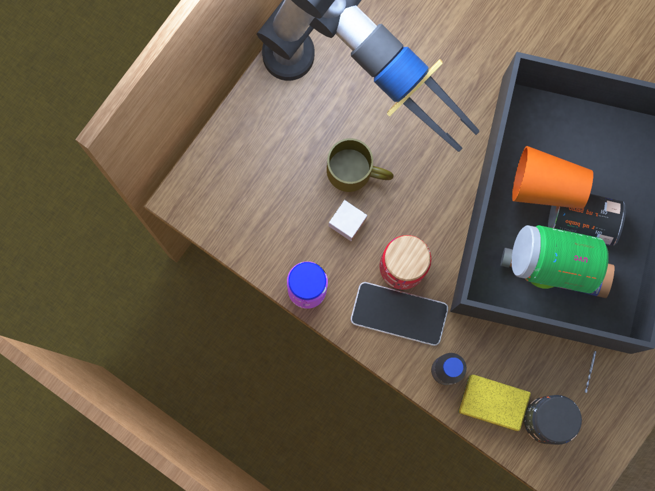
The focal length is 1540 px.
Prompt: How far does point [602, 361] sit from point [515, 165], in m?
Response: 0.35 metres

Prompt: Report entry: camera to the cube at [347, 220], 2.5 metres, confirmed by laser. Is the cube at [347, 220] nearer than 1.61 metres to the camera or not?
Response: no

